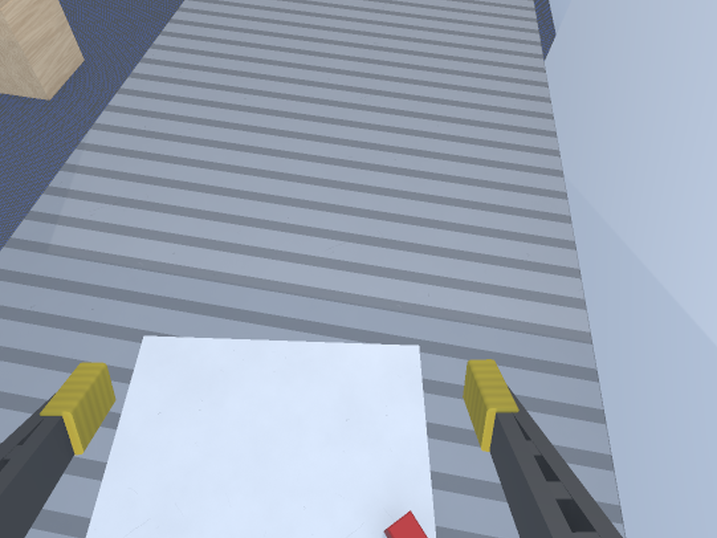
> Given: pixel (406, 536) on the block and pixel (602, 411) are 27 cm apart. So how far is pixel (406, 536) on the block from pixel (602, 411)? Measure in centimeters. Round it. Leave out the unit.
27
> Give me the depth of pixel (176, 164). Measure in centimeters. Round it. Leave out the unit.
71
